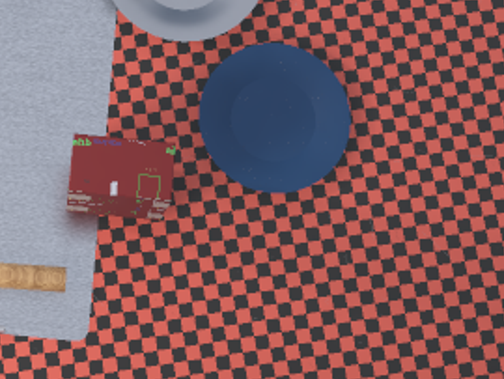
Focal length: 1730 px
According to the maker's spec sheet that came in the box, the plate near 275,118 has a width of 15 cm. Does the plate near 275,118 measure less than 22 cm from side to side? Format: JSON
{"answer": true}
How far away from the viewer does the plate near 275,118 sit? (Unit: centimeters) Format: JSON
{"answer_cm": 175}
